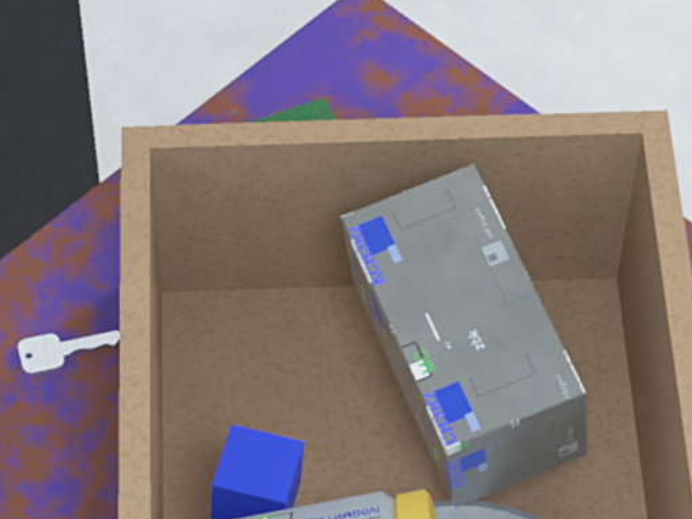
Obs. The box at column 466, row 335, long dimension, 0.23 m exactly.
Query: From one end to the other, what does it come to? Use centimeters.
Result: 23 cm
